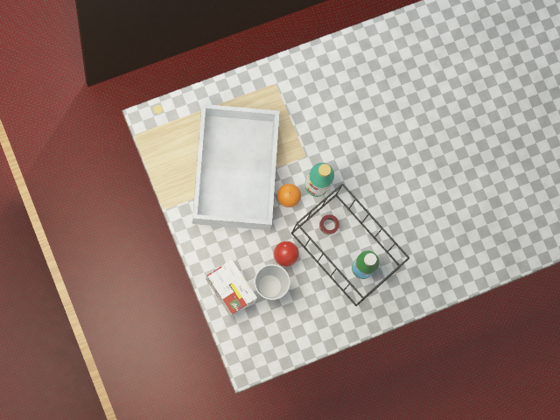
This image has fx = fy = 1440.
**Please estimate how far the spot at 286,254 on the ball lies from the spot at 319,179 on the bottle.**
0.21m

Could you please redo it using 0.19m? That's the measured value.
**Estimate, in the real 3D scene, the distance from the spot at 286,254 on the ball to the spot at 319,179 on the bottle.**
0.19m

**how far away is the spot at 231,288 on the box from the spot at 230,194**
0.24m

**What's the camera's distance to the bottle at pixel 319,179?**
3.32m

